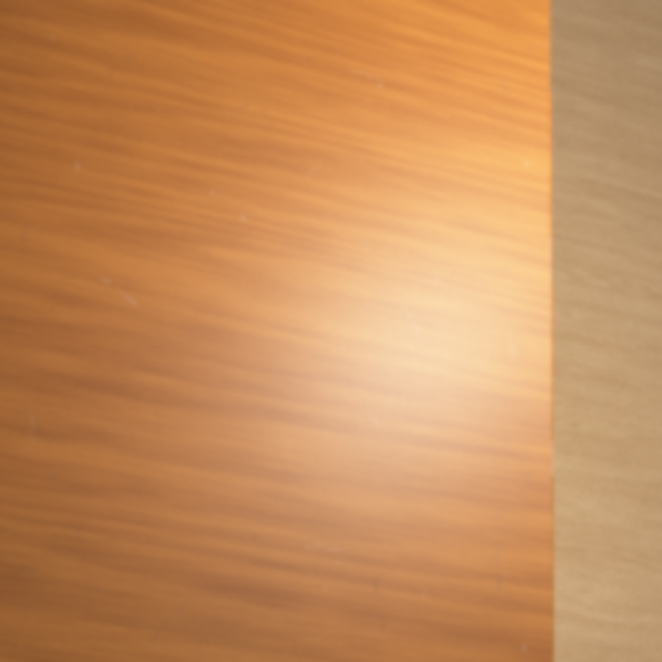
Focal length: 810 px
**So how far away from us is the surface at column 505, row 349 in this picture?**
The surface at column 505, row 349 has a depth from the camera of 48.8cm.

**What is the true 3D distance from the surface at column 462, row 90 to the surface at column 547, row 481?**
Between the surface at column 462, row 90 and the surface at column 547, row 481, the distance is 26.1cm.

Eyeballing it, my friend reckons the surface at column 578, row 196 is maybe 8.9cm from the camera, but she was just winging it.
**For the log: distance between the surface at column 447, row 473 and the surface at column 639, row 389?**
Straight-line distance, the surface at column 447, row 473 to the surface at column 639, row 389: 104.6cm.

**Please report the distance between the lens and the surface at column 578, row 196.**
The z-distance from the camera to the surface at column 578, row 196 is 152cm.

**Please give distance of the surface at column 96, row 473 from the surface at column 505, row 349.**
Between the surface at column 96, row 473 and the surface at column 505, row 349, the distance is 24.7cm.

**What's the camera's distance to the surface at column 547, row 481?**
The distance from the camera to the surface at column 547, row 481 is 46.1cm.

